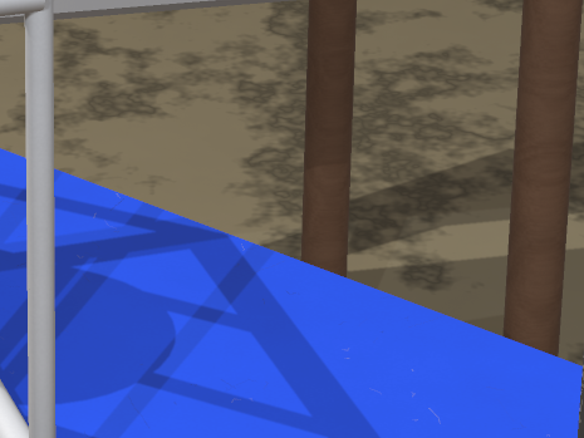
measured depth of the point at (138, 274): 96.3 cm.
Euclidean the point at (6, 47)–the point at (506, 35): 36.6 cm.
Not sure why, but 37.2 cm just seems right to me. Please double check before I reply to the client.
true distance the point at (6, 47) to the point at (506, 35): 36.6 cm.
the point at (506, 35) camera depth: 268.1 cm.
